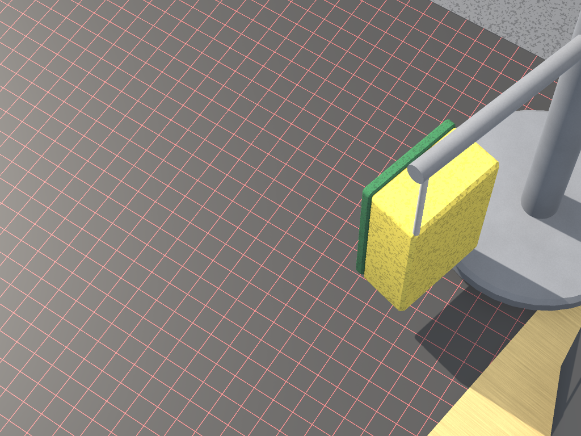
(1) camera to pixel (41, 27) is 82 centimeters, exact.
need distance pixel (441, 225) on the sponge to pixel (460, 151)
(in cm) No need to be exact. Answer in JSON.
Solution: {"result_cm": 8}
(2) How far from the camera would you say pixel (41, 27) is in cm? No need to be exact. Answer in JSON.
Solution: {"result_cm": 82}
